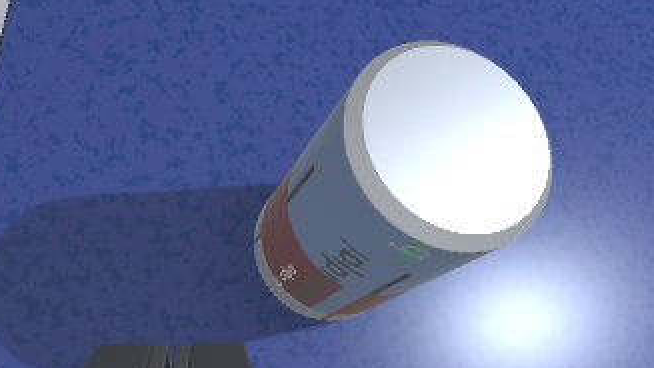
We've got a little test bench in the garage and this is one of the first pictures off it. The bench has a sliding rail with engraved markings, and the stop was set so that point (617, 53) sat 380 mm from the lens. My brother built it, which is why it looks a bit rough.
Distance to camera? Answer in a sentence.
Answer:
The depth is 380 mm.
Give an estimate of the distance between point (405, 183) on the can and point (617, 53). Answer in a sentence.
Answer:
I get 260 mm.
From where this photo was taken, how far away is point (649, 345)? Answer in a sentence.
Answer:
That's 319 mm.
